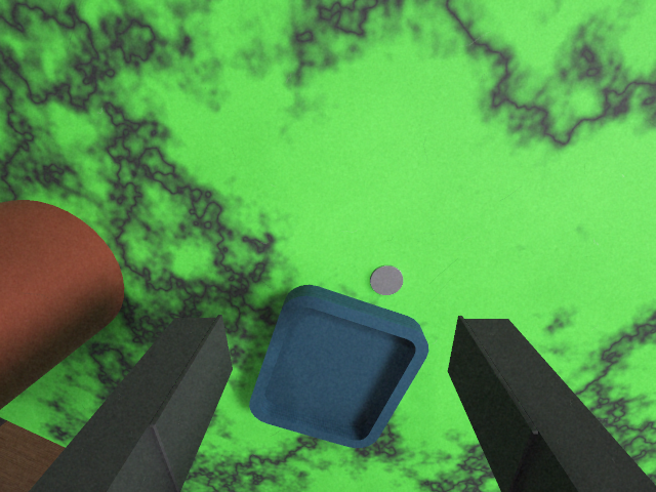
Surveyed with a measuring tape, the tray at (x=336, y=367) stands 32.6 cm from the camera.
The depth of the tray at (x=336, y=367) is 32.6 cm.
